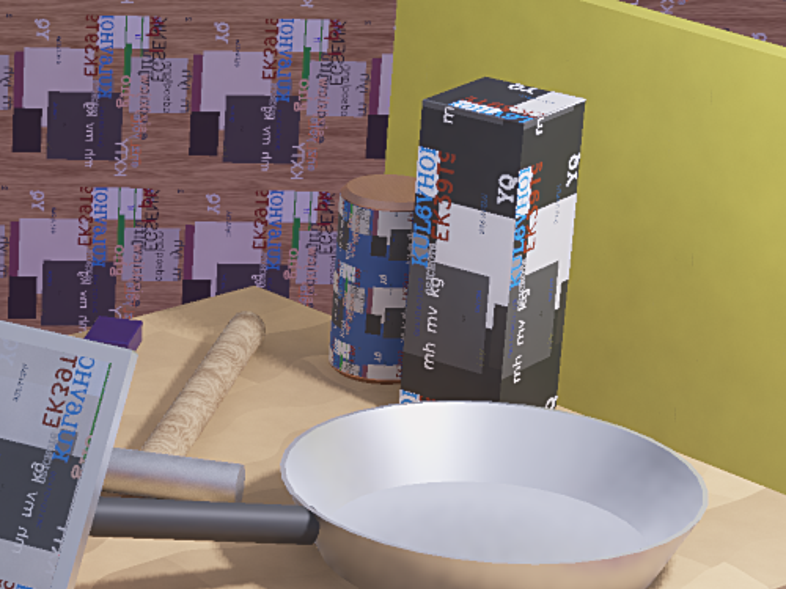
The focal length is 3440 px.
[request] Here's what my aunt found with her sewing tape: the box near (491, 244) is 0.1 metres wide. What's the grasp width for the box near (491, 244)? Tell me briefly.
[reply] From what you told me, 0.1 metres.
